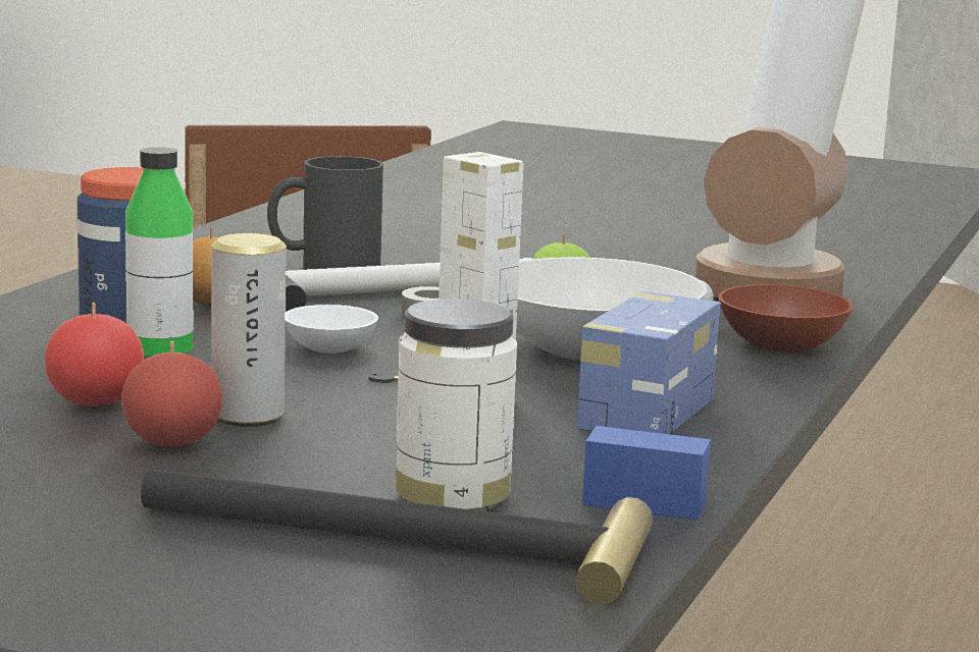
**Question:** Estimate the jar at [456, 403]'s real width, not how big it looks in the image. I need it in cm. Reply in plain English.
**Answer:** The width of the jar at [456, 403] is 7.4 cm.

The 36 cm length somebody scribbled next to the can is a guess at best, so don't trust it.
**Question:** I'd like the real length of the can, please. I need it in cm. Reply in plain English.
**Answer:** The span of the can along its longest direction is 13.9 cm.

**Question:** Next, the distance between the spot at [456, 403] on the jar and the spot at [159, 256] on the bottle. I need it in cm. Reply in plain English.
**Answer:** The spot at [456, 403] on the jar and the spot at [159, 256] on the bottle are 42 cm apart.

